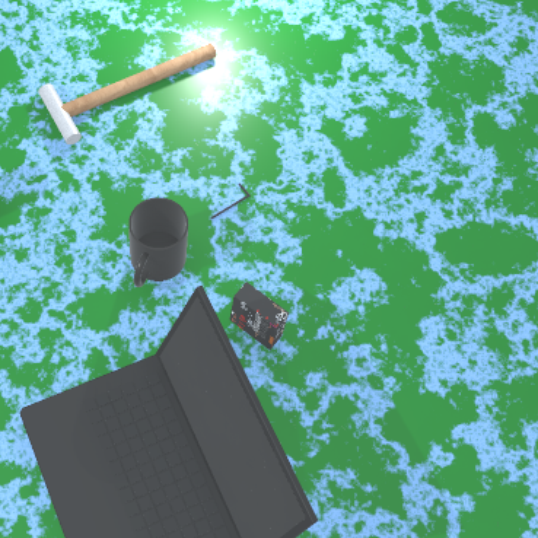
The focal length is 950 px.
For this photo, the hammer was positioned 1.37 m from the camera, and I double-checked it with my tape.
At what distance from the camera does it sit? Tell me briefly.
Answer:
Seen from the camera, the hammer lies at a depth of 1.37 m.
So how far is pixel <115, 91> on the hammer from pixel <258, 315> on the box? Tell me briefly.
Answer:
Going straight from pixel <115, 91> on the hammer to pixel <258, 315> on the box covers 0.42 m.
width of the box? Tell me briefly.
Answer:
The box has a width of 0.07 m.
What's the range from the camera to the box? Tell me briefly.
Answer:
The z-distance from the camera to the box is 1.14 m.
